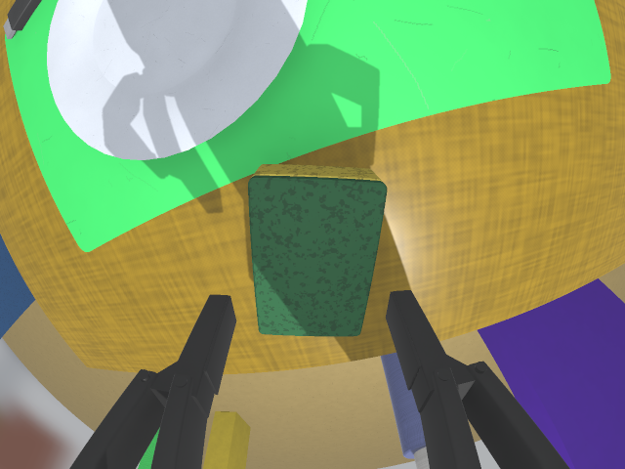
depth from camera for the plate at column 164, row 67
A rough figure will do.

5 inches

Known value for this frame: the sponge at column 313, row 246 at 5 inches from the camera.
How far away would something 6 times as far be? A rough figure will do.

30 inches

